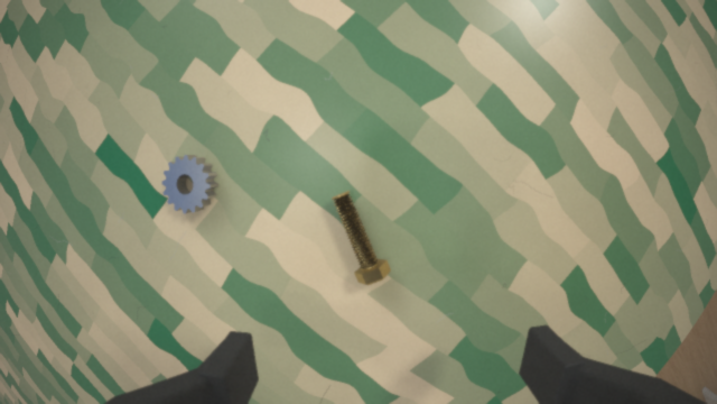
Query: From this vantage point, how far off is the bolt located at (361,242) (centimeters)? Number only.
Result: 13.1
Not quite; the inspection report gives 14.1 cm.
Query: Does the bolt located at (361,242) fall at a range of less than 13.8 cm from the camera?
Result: No
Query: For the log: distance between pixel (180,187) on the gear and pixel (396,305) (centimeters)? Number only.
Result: 11.7
